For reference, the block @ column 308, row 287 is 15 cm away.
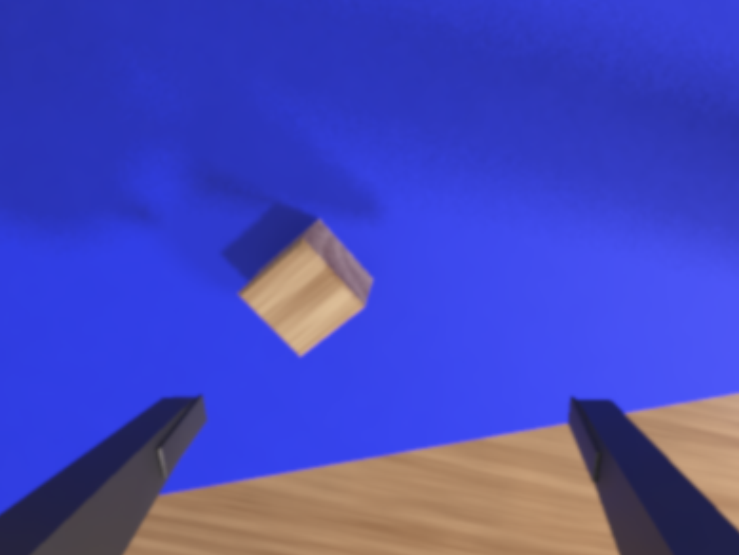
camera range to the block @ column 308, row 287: 15 cm.
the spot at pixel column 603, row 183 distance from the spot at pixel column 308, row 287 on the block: 9.6 cm.
